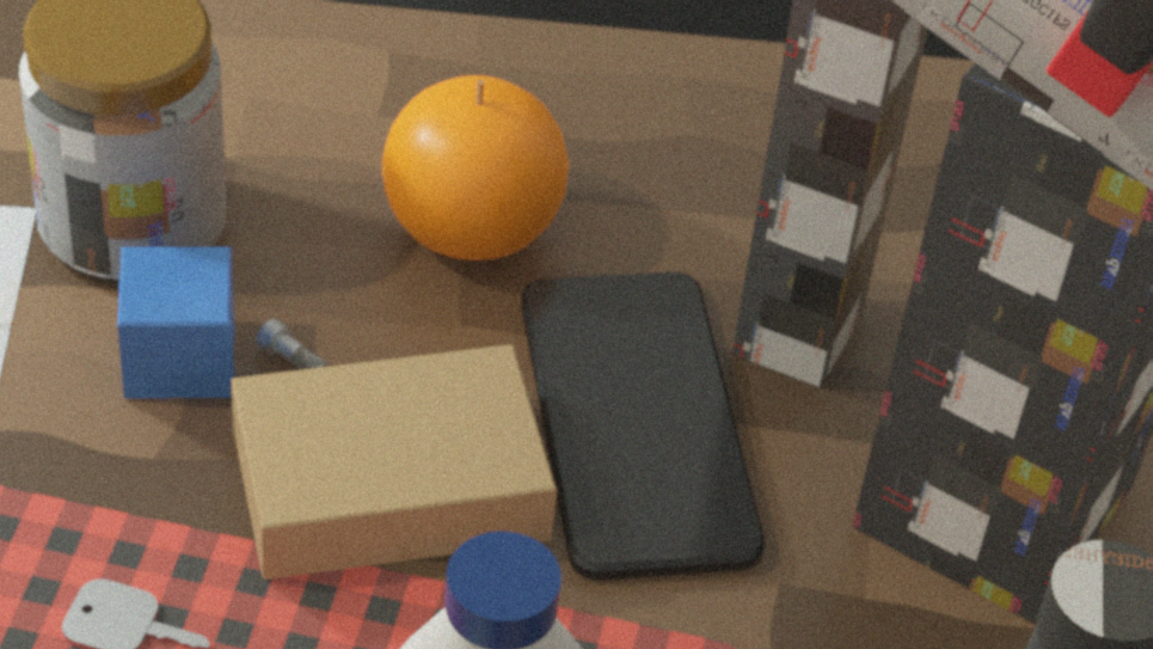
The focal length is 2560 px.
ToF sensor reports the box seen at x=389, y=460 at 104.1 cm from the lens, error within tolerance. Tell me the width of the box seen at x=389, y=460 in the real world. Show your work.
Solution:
Distance: about 104.1 cm (as stated)
Endpoints: (381, 361), (408, 559)
Size in the image = sqrt((408 - 381)^2 + (559 - 361)^2) = 200 px
Physical size = distance * size in the image / focal length = 104.1 * 200 / 2560 = 8.1 cm
